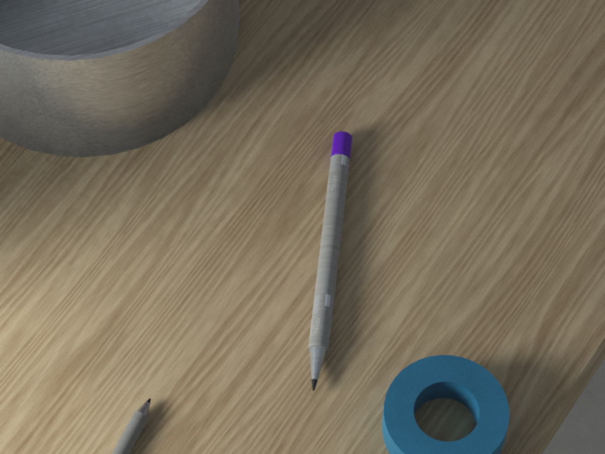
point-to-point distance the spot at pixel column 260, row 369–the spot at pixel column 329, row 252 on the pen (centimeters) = 7
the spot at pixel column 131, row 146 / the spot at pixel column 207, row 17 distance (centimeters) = 9
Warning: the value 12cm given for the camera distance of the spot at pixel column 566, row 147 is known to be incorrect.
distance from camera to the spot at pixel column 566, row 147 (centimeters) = 115
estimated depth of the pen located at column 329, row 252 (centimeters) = 111
